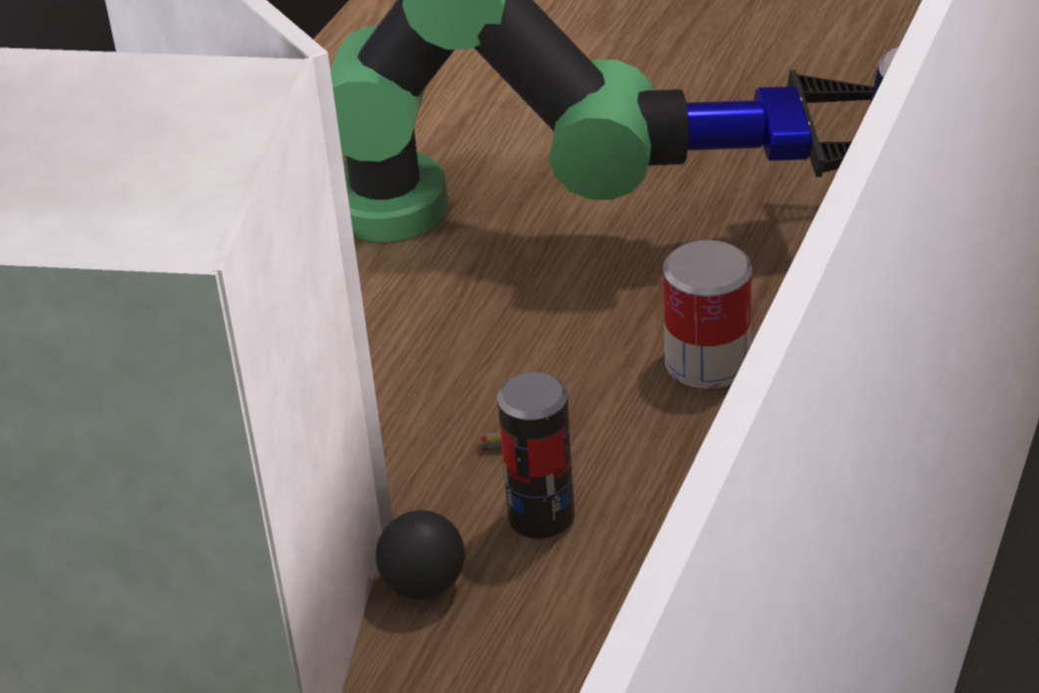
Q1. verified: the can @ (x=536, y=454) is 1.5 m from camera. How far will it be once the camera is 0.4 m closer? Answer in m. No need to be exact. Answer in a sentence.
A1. It works out to 1.1 m.

